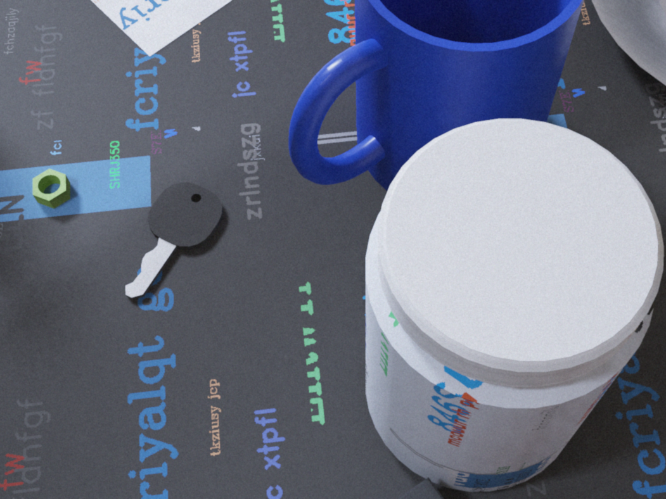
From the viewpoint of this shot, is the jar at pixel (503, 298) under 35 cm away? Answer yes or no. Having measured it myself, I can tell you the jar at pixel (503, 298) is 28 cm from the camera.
yes

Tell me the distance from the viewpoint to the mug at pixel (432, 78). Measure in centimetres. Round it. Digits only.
38

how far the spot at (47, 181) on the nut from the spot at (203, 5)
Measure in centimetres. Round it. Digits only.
14

